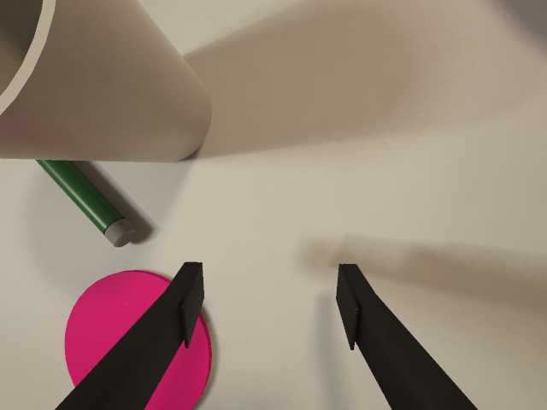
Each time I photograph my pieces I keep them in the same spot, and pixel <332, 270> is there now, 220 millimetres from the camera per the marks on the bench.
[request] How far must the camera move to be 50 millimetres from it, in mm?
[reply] That would be 170 millimetres.
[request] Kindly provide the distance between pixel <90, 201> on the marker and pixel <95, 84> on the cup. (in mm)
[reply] I get 142 millimetres.
